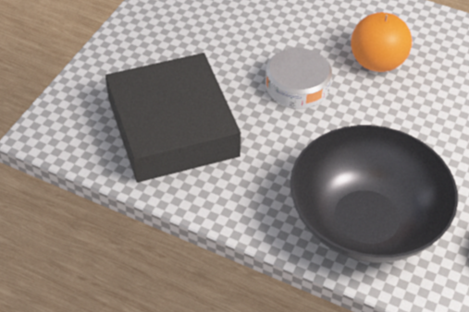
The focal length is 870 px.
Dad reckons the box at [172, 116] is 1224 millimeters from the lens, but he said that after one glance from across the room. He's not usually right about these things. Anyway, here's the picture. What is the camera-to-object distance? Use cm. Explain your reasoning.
Real span ≈ 13.4 cm
Opposite edges: (119, 129), (226, 102)
Apparent span = √((226 - 119)² + (129 - 102)²) = 110 px
Distance = focal length × real span / apparent span = 870 × 13.4 / 110 = 106.0 cm
